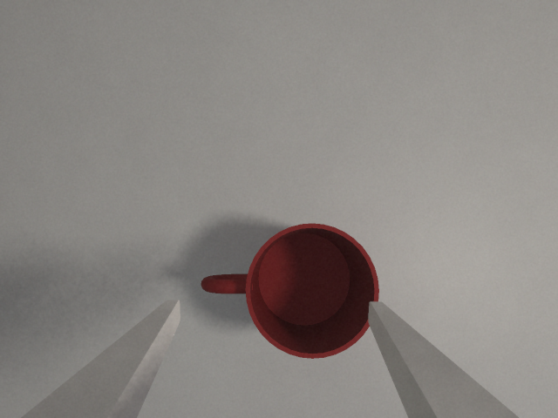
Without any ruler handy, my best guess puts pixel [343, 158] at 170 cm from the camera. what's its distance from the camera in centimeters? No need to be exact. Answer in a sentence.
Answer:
I'd estimate 37 cm.
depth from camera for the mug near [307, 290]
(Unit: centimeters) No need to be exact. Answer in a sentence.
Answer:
It's about 35 cm away.
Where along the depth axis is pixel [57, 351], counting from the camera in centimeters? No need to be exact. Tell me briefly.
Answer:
Depth: 35 cm.
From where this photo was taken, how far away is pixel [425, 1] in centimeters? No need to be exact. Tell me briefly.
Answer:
Roughly 38 cm.
